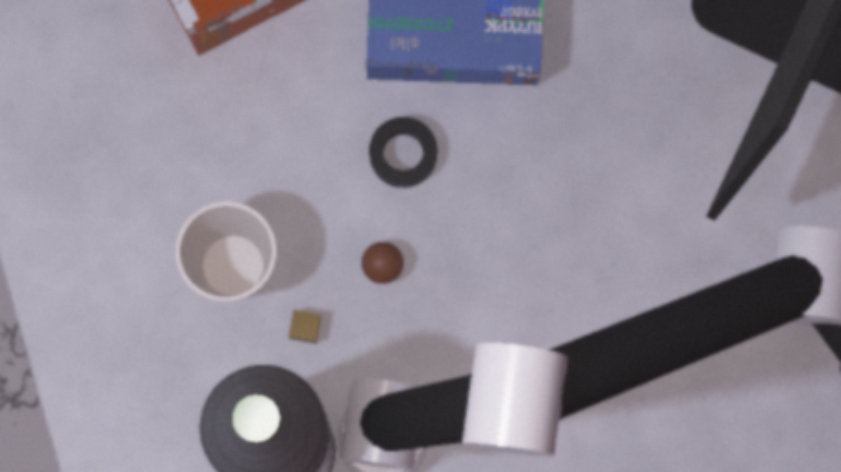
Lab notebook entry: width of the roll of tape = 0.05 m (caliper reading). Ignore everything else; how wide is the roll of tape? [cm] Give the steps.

Real size = 5.0 cm (as stated)
No estimate is needed, so the answer is 5.0 cm.
